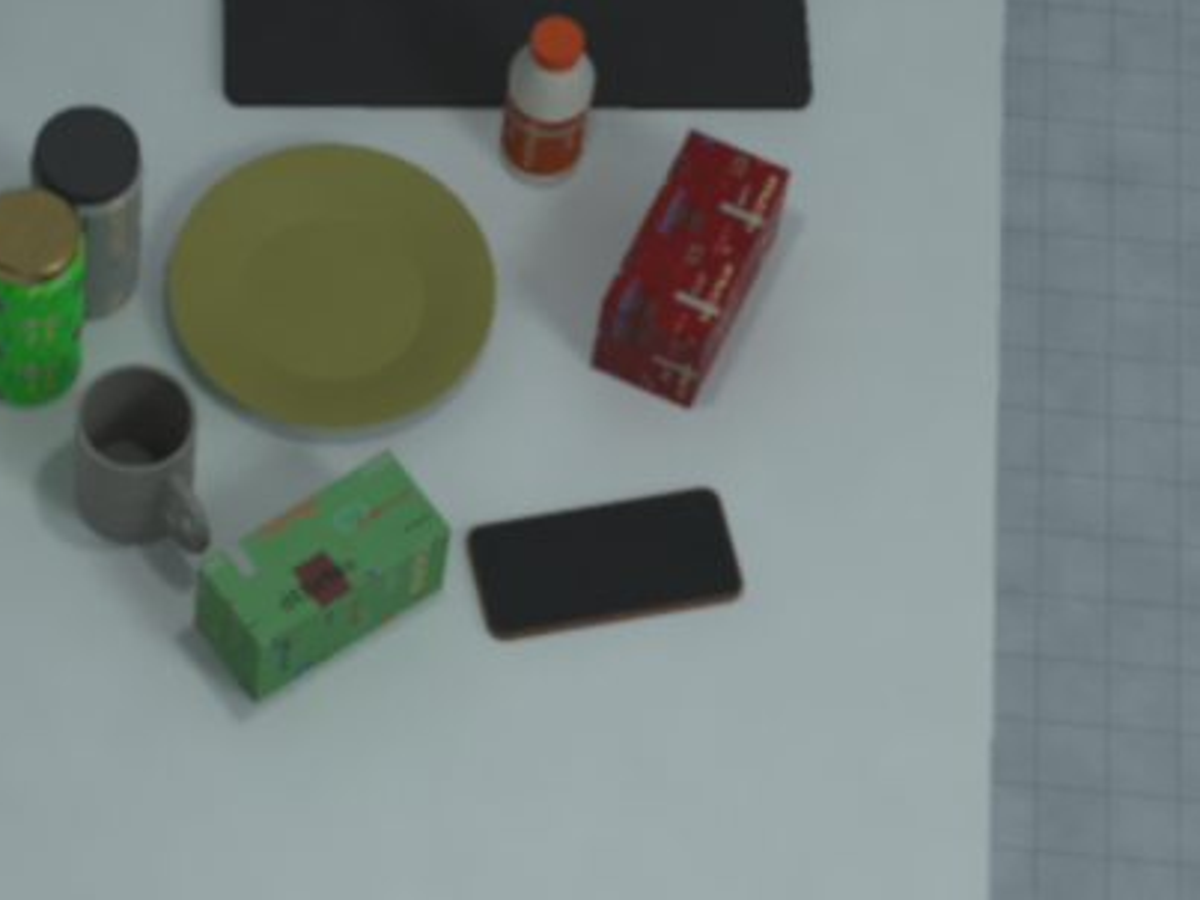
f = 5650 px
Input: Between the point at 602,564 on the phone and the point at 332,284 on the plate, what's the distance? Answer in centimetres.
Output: Approximately 24 cm.
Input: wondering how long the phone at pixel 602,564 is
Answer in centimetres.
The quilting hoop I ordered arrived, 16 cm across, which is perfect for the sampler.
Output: Approximately 15 cm.
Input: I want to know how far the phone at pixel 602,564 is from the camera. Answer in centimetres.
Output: Approximately 321 cm.
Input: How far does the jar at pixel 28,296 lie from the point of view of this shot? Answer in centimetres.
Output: Approximately 314 cm.
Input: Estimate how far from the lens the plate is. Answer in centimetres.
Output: Approximately 330 cm.
